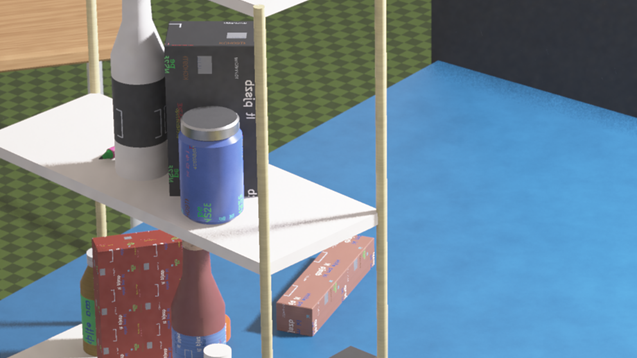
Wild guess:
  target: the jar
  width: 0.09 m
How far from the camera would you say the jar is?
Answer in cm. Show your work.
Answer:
Real span ≈ 6.6 cm
Edges: (179, 166), (242, 164)
Apparent span = sqrt((242 - 179)^2 + (166 - 164)^2) = 63 px
Focal length ≈ 3330 px
Depth = focal length * real span / apparent span = 3330 * 6.6 / 63 = 348.9 cm
